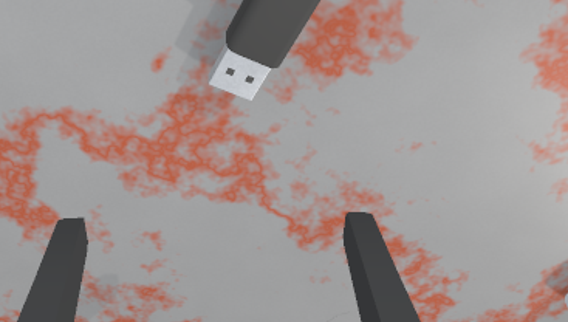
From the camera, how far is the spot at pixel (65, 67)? 6.1 inches
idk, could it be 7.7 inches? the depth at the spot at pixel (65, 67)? 6.1 inches
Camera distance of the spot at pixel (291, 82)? 6.5 inches
